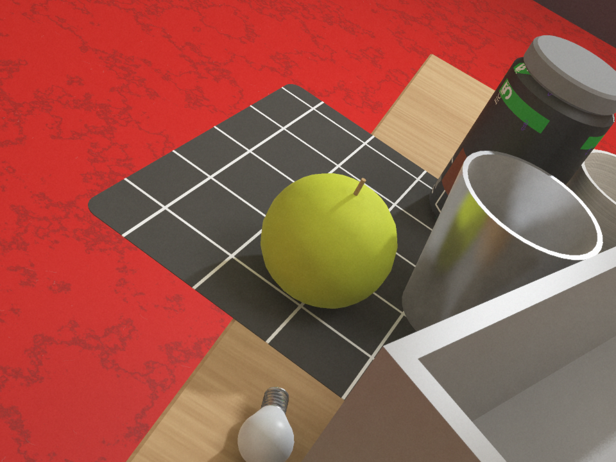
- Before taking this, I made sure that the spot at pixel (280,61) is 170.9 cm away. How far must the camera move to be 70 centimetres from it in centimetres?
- 100.9 centimetres
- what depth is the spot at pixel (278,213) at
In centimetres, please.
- 32.2 centimetres
